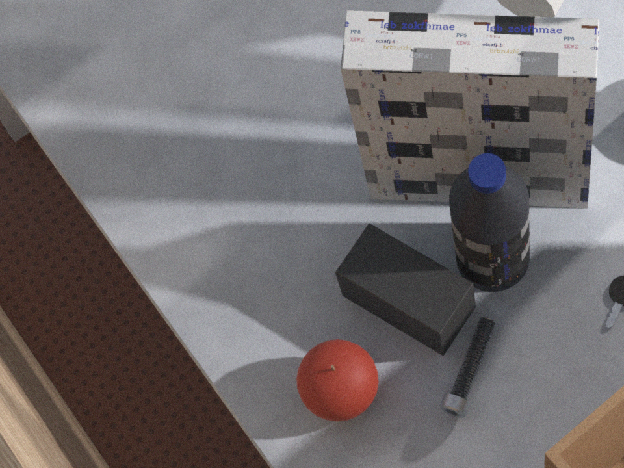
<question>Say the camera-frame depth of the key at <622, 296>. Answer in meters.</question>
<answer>1.6 m.</answer>
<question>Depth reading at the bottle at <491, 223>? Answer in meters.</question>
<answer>1.48 m.</answer>
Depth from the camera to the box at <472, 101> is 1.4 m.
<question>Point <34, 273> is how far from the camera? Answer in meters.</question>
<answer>2.3 m.</answer>
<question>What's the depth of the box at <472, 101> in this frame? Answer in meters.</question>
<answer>1.4 m.</answer>
